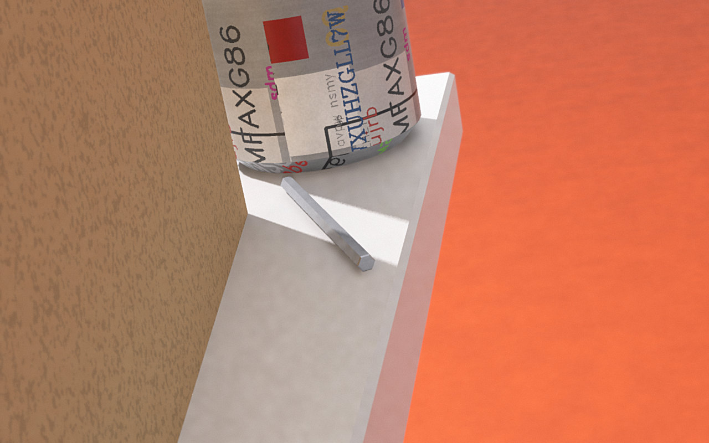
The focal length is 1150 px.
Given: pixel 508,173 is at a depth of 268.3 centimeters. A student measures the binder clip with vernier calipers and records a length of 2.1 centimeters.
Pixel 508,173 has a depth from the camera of 268.3 centimeters.
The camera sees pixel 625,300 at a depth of 197.3 centimeters.
